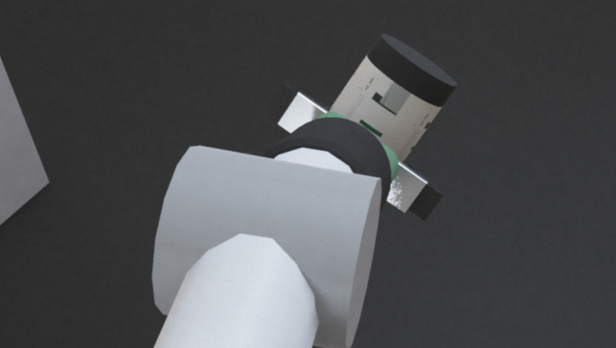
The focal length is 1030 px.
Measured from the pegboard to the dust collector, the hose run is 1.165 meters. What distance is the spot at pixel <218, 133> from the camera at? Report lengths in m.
1.785 meters
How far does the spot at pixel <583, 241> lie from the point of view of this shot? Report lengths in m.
1.641 meters
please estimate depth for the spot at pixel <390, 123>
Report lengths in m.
0.594 meters
